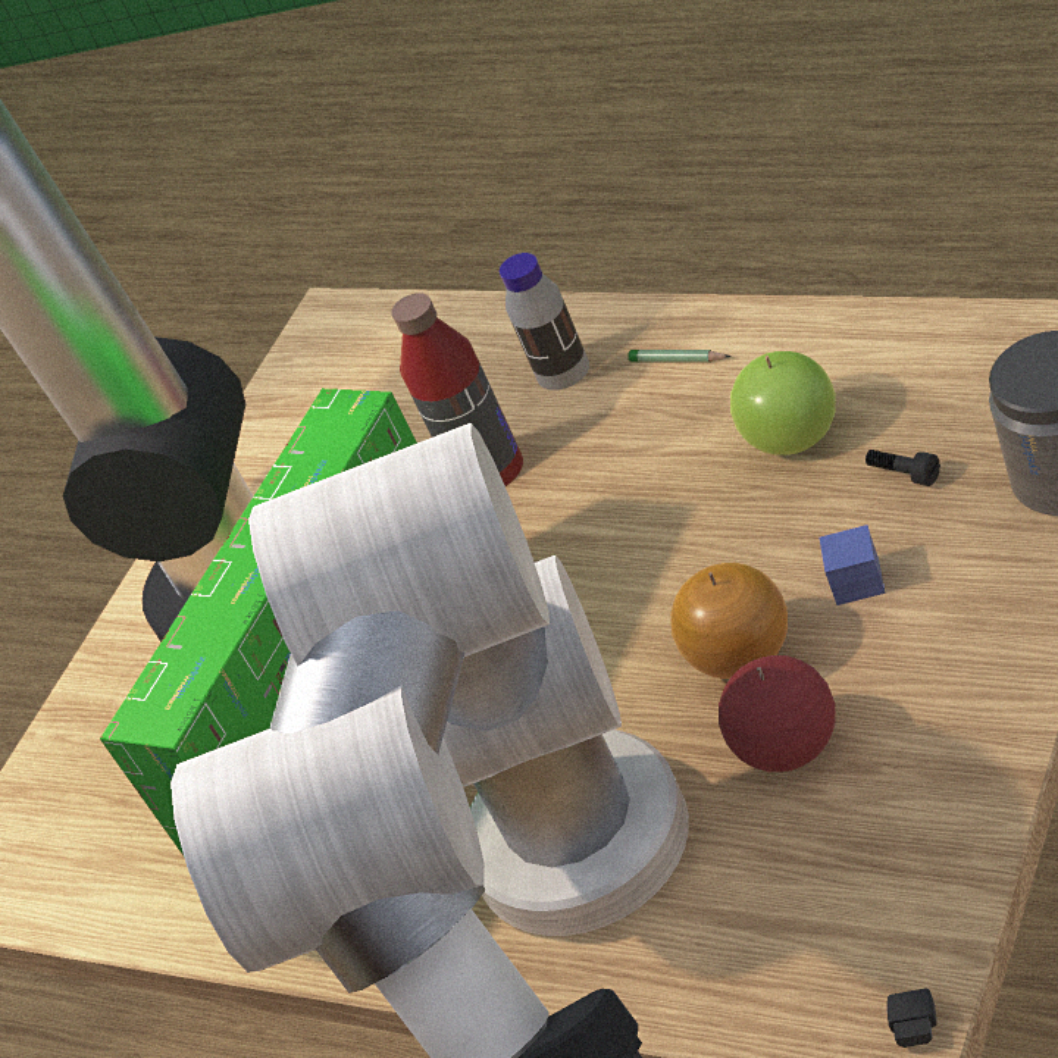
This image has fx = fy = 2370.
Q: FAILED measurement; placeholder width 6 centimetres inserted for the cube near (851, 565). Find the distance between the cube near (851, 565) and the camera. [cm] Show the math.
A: True size ≈ 3.6 cm
Endpoints: (825, 572), (877, 558)
Size in pixels = √((877 − 825)² + (572 − 558)²) = 54 px
Distance from the camera = focal length × true size ÷ size in pixels = 2370 × 3.6 ÷ 54 = 158.0 cm
